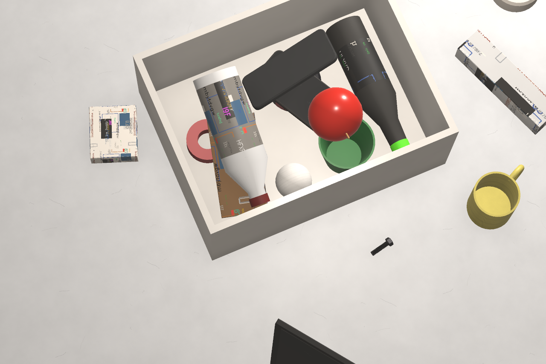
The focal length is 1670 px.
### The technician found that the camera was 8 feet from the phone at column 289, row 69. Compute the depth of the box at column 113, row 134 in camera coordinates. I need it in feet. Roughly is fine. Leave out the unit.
8

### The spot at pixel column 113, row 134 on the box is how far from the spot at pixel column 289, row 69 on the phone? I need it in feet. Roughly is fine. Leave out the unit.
1

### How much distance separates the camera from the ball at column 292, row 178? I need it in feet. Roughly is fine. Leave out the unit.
8

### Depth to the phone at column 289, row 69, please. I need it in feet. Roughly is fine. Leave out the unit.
8

